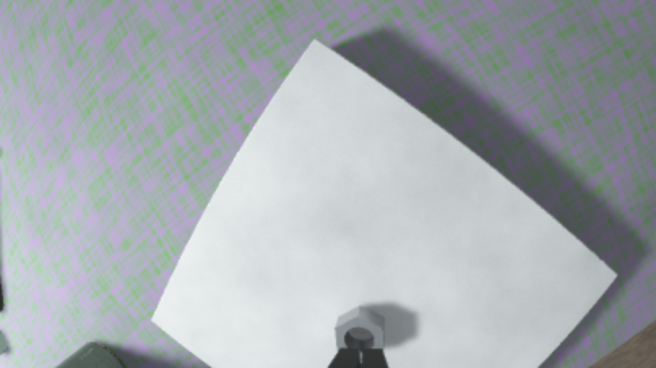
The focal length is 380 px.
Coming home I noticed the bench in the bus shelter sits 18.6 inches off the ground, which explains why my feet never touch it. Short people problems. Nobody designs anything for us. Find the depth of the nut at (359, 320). I'd say 7.5 inches.
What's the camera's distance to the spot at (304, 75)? It's roughly 7.5 inches from the lens.
